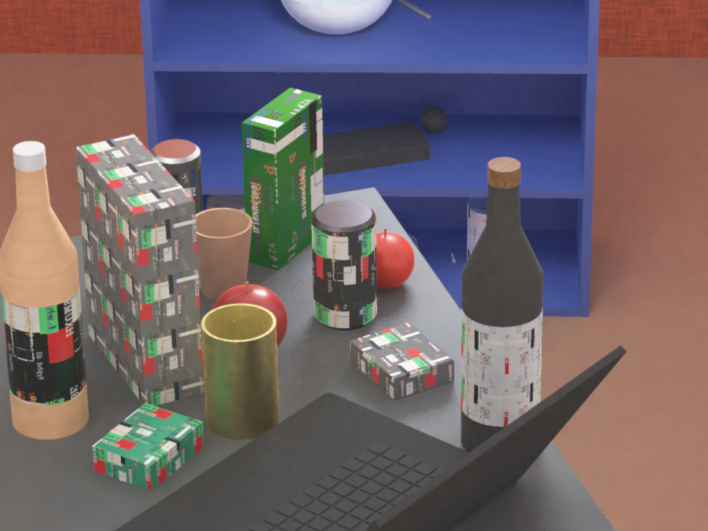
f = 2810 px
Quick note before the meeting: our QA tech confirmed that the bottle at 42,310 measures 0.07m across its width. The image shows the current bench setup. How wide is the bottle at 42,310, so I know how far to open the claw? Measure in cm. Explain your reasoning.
Physical size ≈ 7.0 cm (given)
No estimate is needed, so the answer is 7.0 cm.
